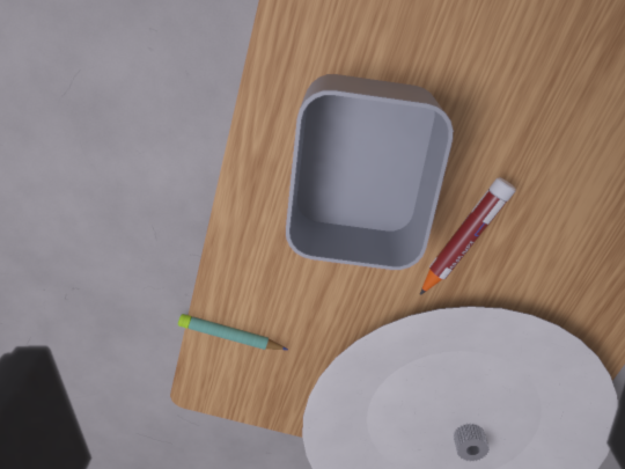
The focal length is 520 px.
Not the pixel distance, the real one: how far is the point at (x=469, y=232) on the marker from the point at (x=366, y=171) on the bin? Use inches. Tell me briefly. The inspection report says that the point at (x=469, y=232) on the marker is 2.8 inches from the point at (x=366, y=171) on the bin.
That's given as 2.8 inches.
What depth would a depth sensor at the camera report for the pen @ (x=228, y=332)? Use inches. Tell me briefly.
That's 13.9 inches.
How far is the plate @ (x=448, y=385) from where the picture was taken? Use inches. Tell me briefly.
14.5 inches from the camera.
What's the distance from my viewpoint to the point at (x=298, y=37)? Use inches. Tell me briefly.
Depth: 10.8 inches.
